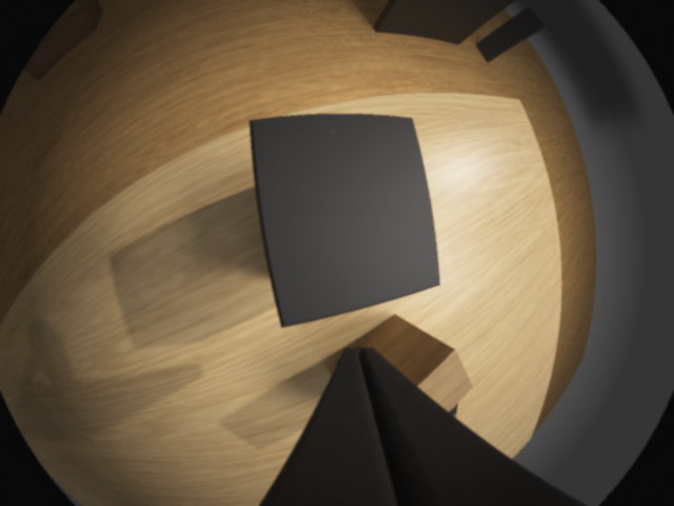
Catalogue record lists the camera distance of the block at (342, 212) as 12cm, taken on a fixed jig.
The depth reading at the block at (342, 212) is 12cm.
